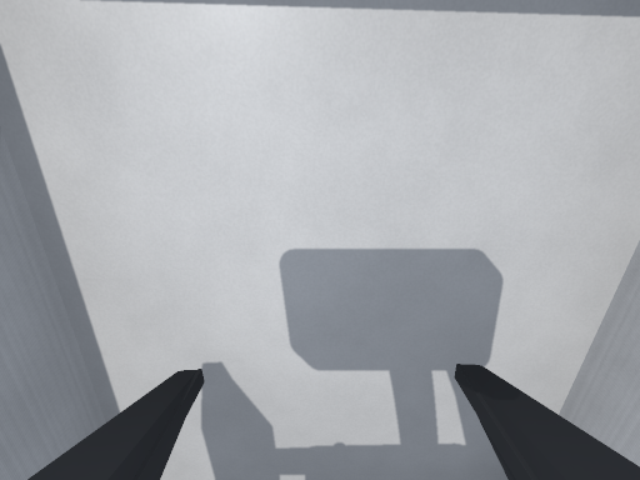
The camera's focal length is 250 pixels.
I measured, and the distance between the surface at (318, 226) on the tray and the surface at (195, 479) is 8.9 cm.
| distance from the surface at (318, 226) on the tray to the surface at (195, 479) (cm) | 8.9 |
